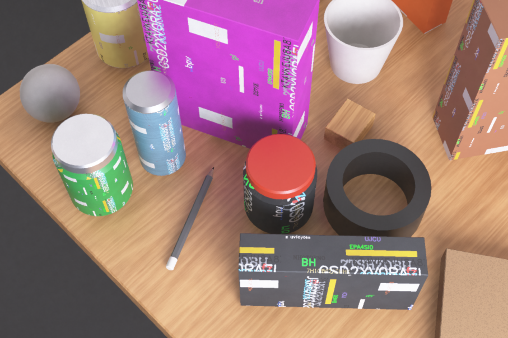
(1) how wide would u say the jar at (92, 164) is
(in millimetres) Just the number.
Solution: 67
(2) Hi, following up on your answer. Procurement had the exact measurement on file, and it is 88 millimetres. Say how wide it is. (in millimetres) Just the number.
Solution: 88
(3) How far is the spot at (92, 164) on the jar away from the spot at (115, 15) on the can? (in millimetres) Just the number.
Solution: 259
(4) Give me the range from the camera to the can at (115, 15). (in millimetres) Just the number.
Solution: 1105
